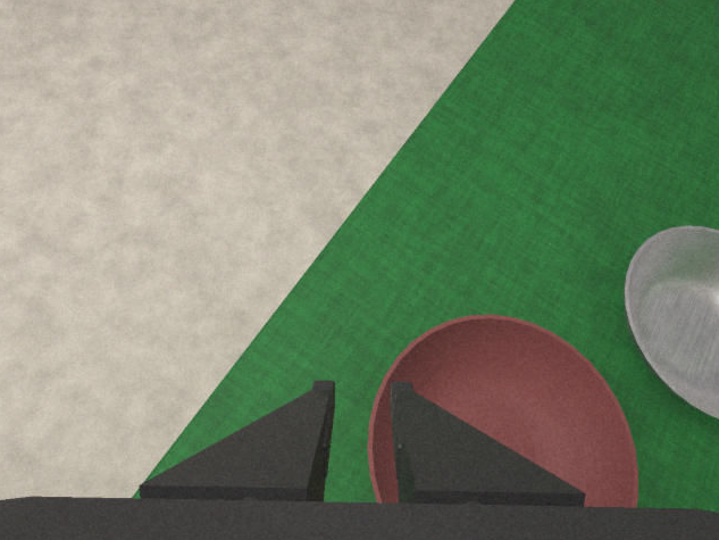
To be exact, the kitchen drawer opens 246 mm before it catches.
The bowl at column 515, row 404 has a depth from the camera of 376 mm.
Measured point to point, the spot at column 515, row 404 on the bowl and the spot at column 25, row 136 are 1337 mm apart.
